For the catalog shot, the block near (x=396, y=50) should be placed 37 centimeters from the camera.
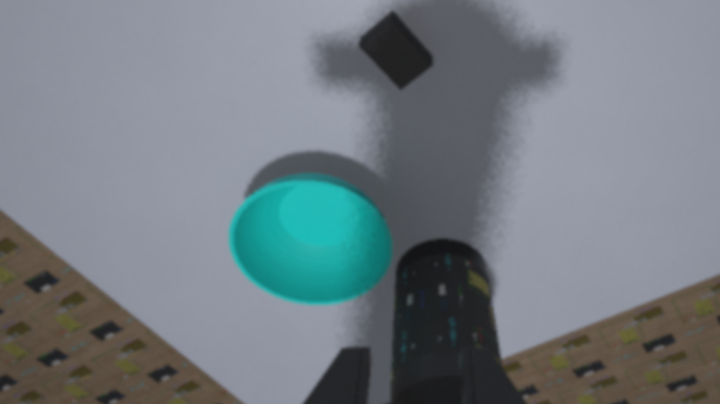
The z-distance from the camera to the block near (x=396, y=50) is 28 centimeters.
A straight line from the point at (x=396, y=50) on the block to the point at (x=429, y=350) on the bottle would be 15 centimeters long.
